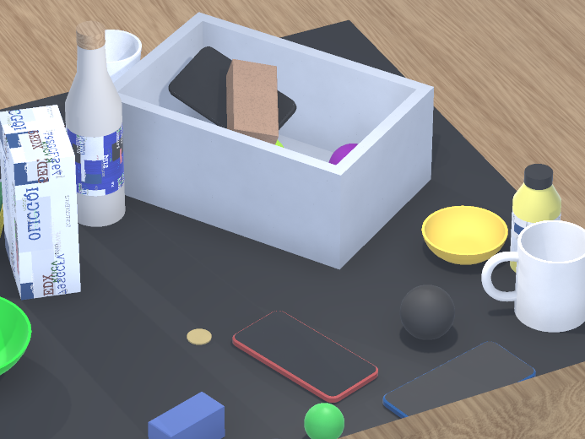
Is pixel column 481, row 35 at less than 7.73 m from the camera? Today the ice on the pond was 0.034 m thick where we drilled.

Yep.

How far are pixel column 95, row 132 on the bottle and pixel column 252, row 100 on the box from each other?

~0.18 m.

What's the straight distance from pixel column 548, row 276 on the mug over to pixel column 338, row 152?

~0.33 m.

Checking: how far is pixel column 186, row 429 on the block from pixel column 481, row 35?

~2.57 m.

